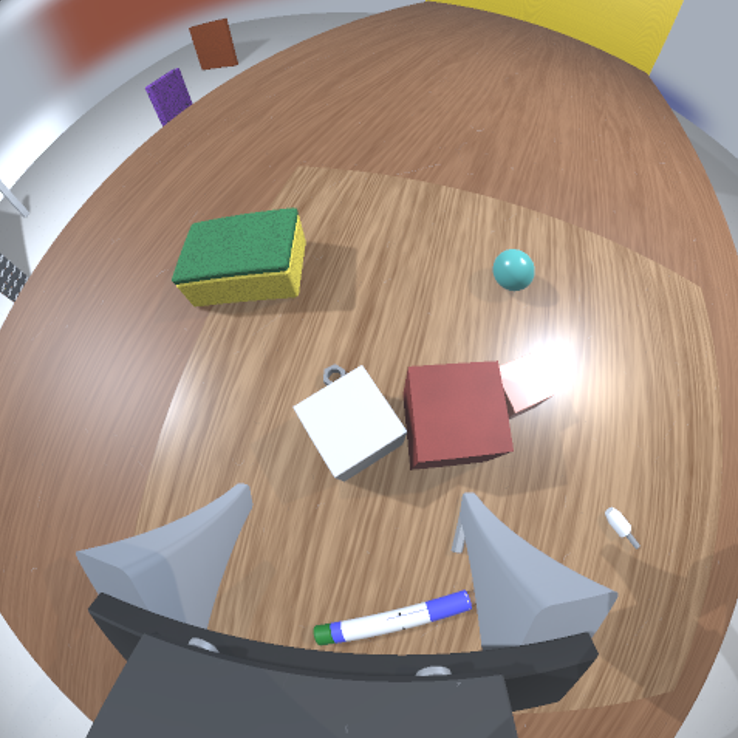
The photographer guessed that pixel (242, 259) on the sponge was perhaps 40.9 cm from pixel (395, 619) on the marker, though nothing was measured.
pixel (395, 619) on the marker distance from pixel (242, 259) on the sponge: 23.4 cm
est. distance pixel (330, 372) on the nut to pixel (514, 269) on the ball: 13.8 cm
